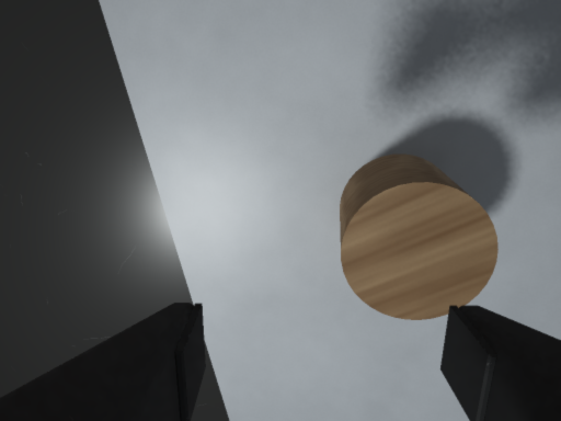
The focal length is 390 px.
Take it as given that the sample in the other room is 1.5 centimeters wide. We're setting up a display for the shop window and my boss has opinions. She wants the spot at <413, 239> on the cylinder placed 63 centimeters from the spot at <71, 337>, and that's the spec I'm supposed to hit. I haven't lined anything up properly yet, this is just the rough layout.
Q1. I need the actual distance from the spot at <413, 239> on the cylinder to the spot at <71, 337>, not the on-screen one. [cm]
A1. Somewhere around 24.9 centimeters.

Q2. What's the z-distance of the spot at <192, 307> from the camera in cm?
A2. Somewhere near 8.5 centimeters.

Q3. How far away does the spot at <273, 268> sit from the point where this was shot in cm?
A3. The depth is 23.7 centimeters.

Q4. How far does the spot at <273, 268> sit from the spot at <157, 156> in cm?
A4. Looks like 9.5 centimeters.

